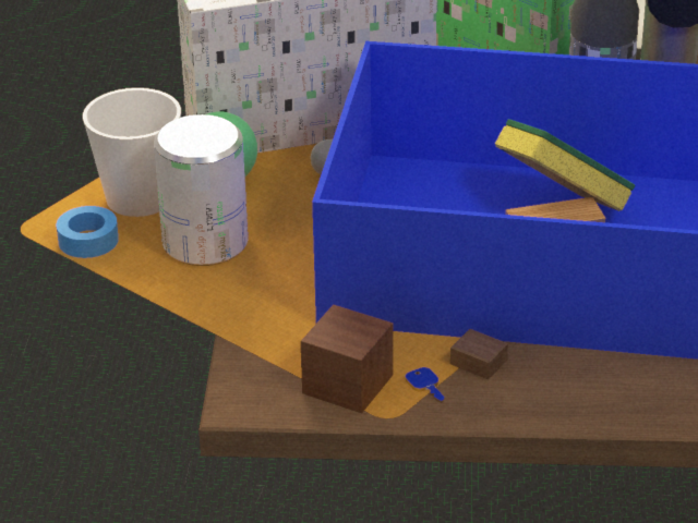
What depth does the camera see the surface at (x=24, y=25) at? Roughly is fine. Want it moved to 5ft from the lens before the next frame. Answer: 13ft
